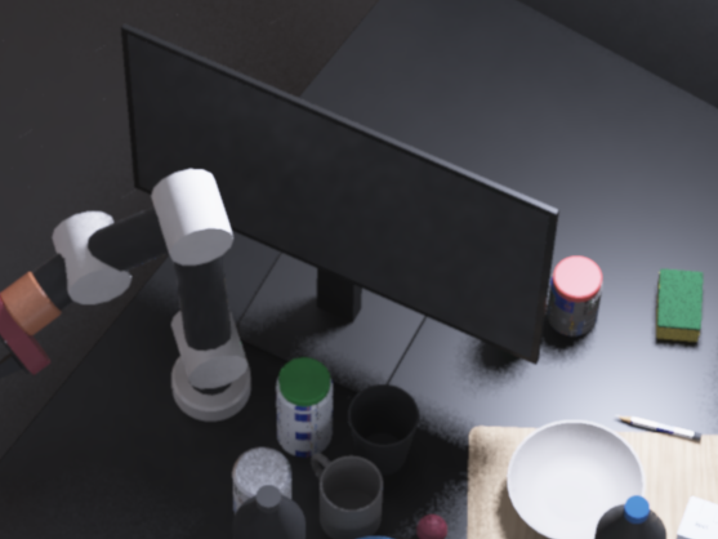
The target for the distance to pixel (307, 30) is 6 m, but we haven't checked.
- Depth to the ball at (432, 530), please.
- 3.93 m.
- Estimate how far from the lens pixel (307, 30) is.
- 5.24 m.
